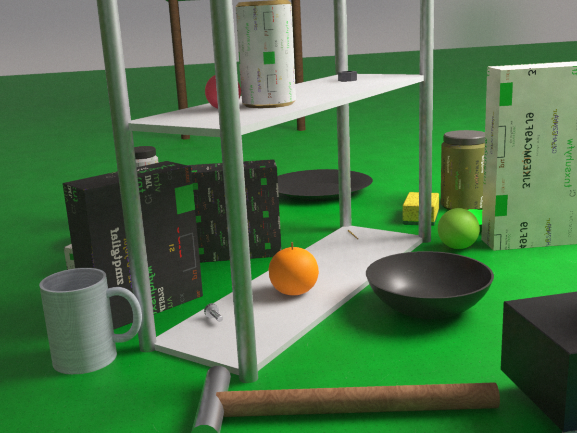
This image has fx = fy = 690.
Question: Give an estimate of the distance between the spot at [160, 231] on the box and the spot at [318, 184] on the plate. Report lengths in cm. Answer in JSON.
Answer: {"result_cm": 68.9}

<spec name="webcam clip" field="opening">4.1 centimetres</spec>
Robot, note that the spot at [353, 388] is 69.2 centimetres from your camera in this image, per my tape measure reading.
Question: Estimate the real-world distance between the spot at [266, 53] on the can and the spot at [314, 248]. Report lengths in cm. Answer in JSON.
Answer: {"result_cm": 42.8}

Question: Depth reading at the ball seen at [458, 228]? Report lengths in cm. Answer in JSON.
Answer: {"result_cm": 109.5}

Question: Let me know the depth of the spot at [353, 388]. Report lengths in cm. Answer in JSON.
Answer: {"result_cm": 69.2}

